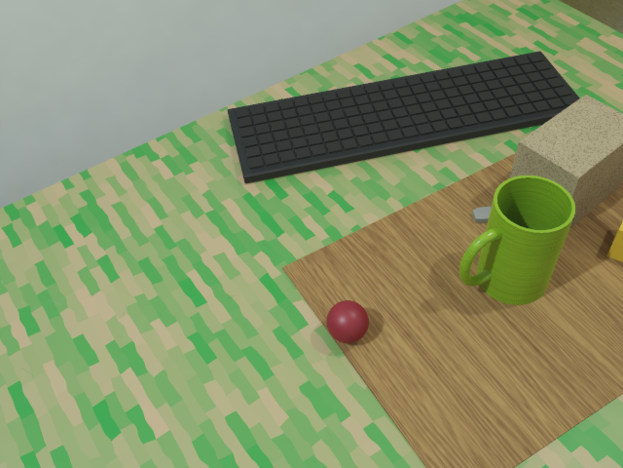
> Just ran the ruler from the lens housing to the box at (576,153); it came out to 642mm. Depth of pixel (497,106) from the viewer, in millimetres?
813
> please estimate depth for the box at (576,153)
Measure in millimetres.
642
